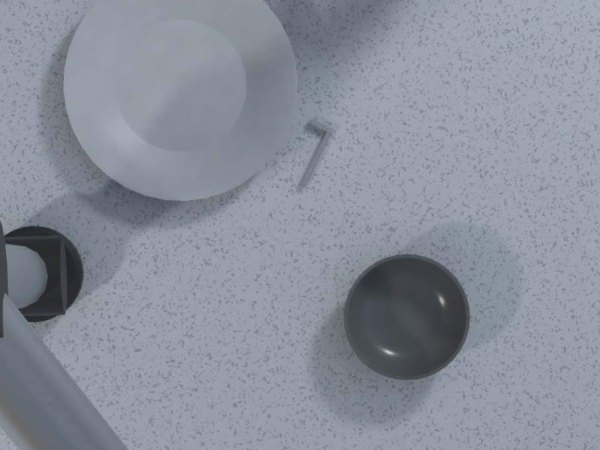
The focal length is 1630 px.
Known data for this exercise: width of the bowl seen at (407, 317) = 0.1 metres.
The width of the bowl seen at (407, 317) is 0.1 metres.
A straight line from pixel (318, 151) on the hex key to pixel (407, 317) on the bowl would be 0.15 metres long.
